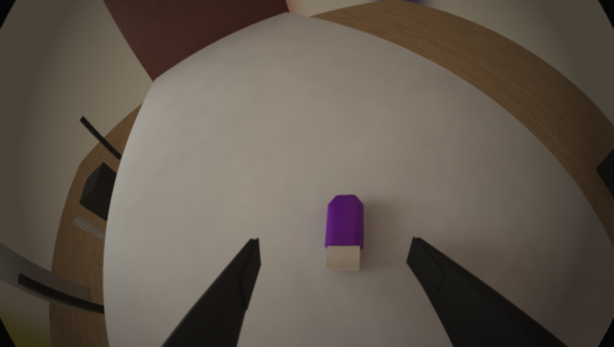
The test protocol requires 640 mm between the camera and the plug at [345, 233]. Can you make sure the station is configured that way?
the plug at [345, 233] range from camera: 114 mm.
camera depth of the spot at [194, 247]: 148 mm.
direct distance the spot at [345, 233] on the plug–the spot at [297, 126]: 120 mm.
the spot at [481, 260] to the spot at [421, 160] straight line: 87 mm.
